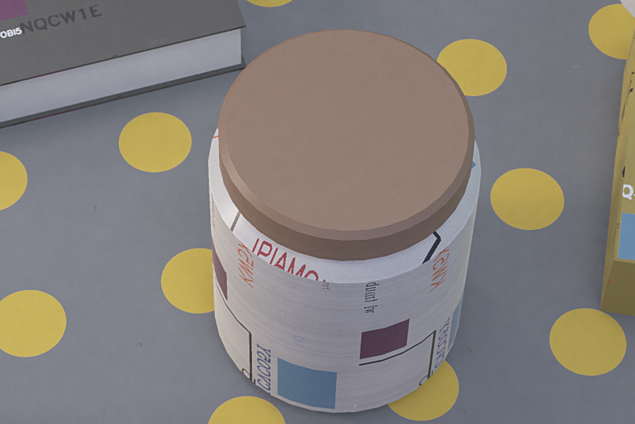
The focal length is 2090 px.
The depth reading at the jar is 586 mm.
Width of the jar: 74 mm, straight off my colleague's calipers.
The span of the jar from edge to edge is 74 mm.
